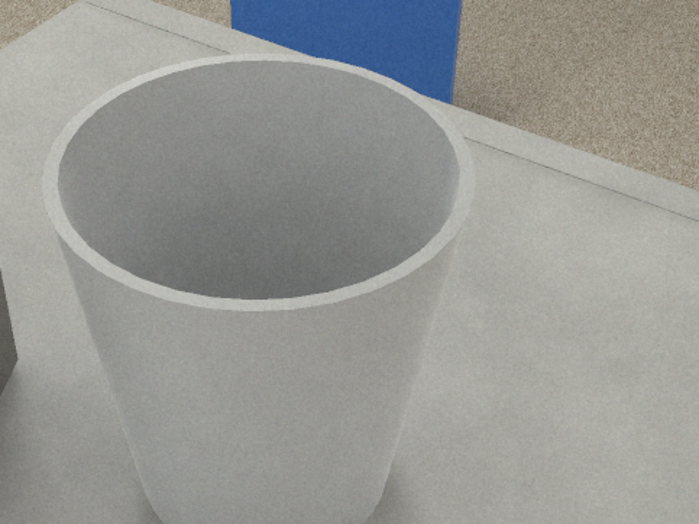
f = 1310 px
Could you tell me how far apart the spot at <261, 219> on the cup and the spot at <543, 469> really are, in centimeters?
9.1 cm
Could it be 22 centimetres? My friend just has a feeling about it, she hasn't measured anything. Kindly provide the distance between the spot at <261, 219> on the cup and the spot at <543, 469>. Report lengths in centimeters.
9.1 cm
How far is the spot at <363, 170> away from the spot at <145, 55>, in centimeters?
18.6 cm
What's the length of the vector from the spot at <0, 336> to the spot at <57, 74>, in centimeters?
14.9 cm
